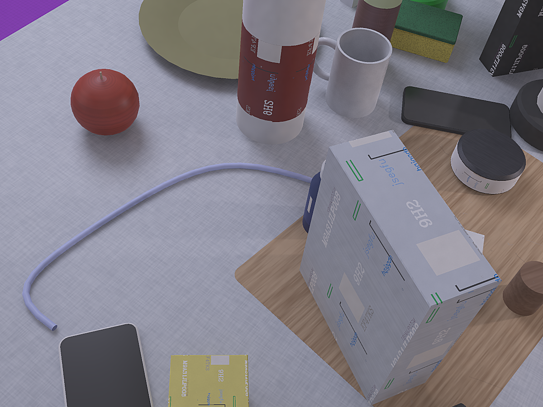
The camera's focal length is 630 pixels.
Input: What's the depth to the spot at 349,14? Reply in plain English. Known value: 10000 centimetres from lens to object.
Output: It looks closer to 97.2 centimetres, so I'd double-check that 10000 centimetres.
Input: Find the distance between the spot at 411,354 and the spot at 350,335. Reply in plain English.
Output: Around 8.8 centimetres, point to point.
